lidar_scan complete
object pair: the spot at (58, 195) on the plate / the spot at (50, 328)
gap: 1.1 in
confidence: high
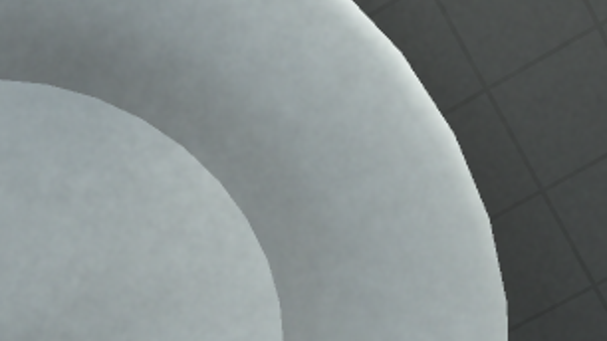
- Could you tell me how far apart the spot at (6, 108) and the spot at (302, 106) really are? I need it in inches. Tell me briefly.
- 2.2 in
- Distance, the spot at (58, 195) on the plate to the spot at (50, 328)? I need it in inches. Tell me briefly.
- No need to estimate: it's 1.1 in.
